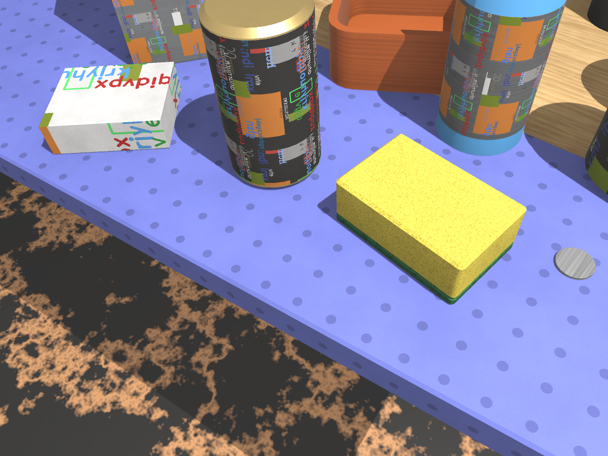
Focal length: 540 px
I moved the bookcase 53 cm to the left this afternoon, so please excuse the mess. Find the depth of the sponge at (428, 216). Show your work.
Real size ≈ 6.9 cm
Edge pixels: (390, 259), (458, 167)
Size in the image = √((458 − 390)² + (259 − 167)²) = 114 px
Depth = focal length × real size ÷ size in the image = 540 × 6.9 ÷ 114 = 32.7 cm
